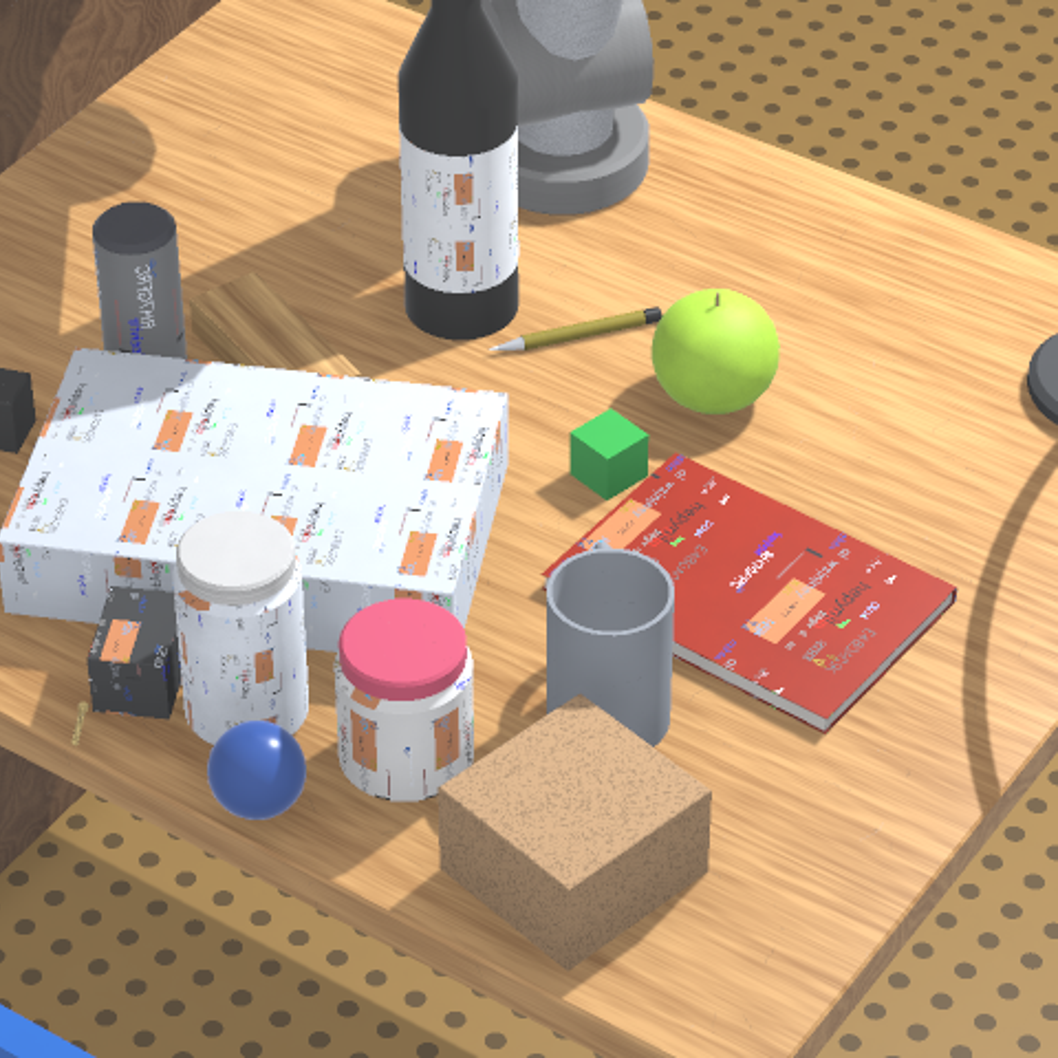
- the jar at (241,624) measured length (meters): 0.12
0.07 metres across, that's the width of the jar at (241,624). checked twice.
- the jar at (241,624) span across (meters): 0.07
